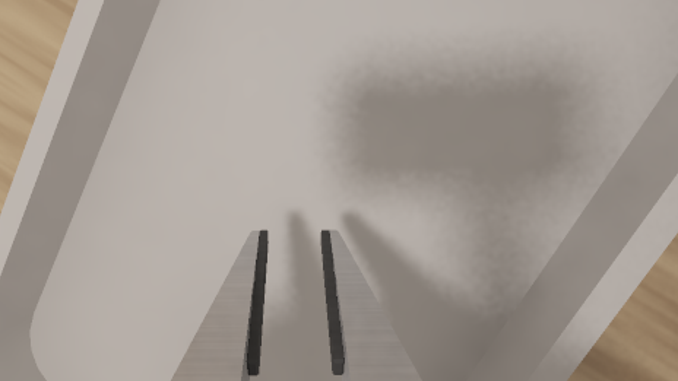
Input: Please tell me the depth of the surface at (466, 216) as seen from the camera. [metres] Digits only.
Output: 0.139
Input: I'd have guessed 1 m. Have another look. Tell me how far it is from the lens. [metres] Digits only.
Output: 0.139
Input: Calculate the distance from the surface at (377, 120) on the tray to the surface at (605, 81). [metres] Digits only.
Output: 0.063
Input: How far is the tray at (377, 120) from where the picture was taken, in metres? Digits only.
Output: 0.136
